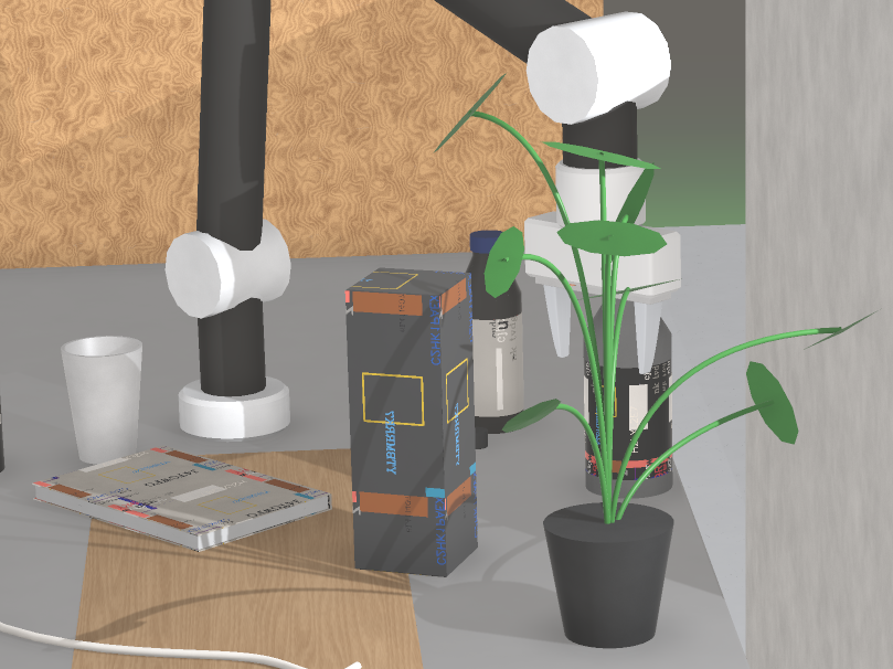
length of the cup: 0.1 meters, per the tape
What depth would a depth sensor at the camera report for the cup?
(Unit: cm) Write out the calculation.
True size = 10.0 cm, as given
Endpoints: (99, 336), (119, 457)
Size in pixels = sqrt((119 - 99)^2 + (457 - 336)^2) = 123 px
Focal length ≈ 3330 px
Depth = focal length * true size / size in pixels = 3330 * 10.0 / 123 = 270.7 cm
